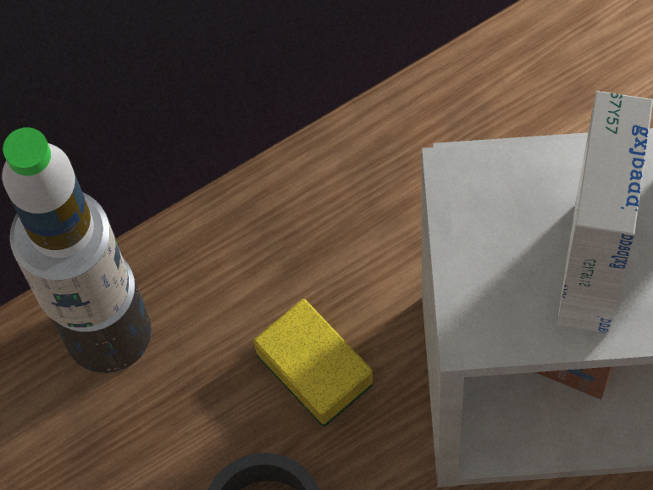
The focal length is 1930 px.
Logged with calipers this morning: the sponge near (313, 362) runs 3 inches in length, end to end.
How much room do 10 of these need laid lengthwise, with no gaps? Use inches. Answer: 30 inches
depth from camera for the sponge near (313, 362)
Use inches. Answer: roughly 51.3 inches
